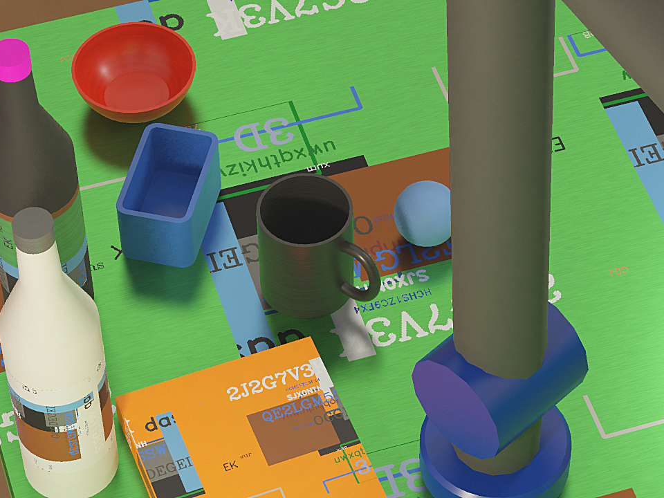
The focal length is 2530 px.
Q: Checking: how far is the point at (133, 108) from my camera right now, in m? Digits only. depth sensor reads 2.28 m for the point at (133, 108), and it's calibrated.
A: 2.28
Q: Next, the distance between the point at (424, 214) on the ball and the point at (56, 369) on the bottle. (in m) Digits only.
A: 0.4
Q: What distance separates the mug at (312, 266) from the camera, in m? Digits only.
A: 2.08
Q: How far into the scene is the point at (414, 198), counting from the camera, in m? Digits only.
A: 2.14
